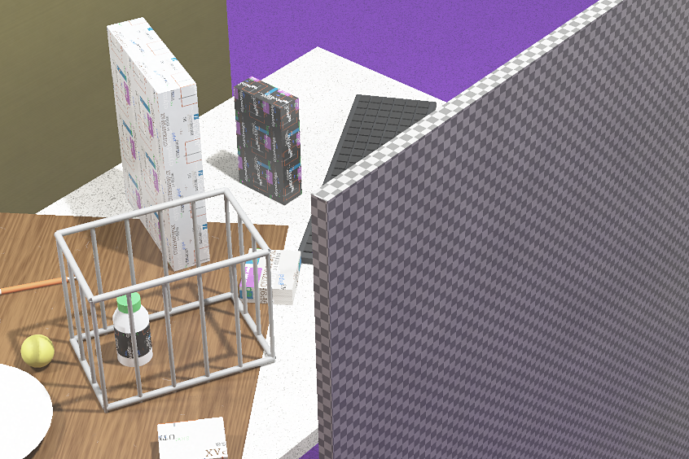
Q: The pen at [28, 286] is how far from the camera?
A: 2.33m
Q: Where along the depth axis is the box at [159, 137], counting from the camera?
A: 2.24m
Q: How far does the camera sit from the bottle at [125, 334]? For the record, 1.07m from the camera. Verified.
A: 1.07m
